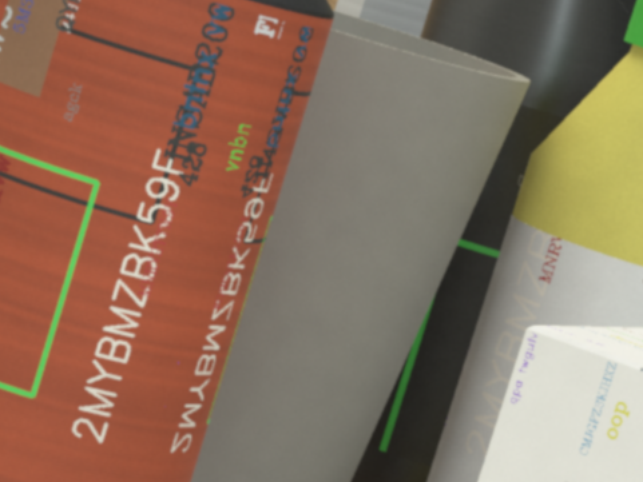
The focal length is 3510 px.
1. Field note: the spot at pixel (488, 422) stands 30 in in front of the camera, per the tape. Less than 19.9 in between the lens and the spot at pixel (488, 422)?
No
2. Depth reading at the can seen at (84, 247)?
26 in
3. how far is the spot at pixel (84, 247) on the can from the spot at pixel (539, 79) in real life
8 in
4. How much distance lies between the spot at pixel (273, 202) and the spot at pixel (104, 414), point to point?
2.2 in
